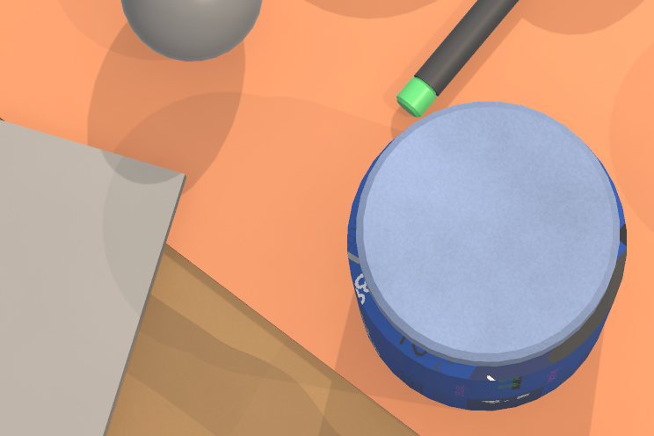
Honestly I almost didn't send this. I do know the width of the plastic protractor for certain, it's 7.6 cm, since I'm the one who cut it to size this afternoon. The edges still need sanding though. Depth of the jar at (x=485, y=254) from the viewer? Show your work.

Real span ≈ 7.5 cm
Edges: (353, 204), (611, 304)
Span in the image = √((611 - 353)² + (304 - 204)²) = 277 px
Focal length ≈ 2760 px
Distance from the camera = focal length · real span / span in the image = 2760 · 7.5 / 277 = 74.7 cm
